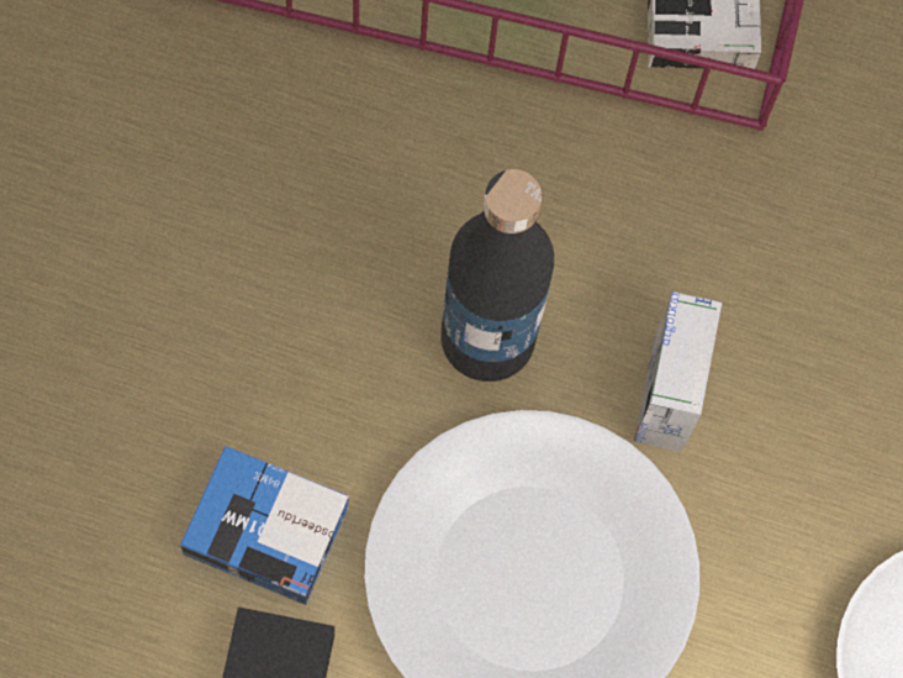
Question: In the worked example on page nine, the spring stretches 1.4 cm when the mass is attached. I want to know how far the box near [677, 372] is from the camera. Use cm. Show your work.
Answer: Actual size ≈ 3.5 cm
Edges: (649, 366), (708, 378)
Apparent size = √((708 − 649)² + (378 − 366)²) = 60 px
Focal length ≈ 2230 px
Distance = focal length × actual size / apparent size = 2230 × 3.5 / 60 = 130.1 cm
